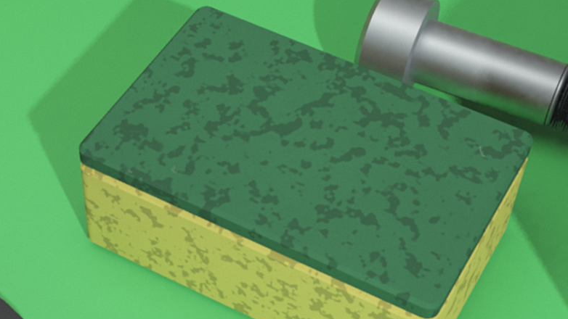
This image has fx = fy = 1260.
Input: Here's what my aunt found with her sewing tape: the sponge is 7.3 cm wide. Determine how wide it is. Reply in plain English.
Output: I'll go with the given 7.3 cm.
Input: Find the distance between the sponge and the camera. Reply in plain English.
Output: Depth: 31.1 cm.
